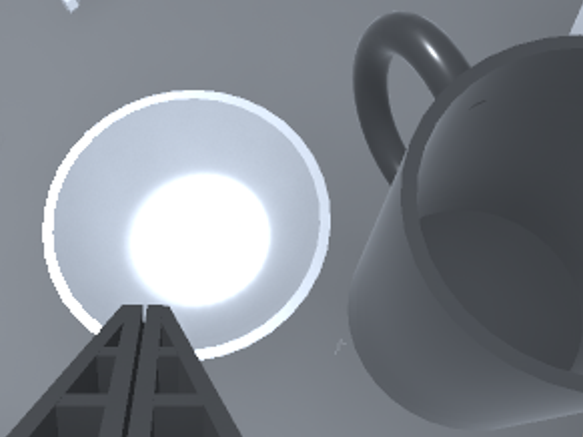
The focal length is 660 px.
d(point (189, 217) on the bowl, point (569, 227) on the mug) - 0.114 metres
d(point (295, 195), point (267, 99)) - 0.046 metres
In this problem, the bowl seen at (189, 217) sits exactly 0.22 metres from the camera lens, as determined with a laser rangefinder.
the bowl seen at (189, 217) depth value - 0.22 metres
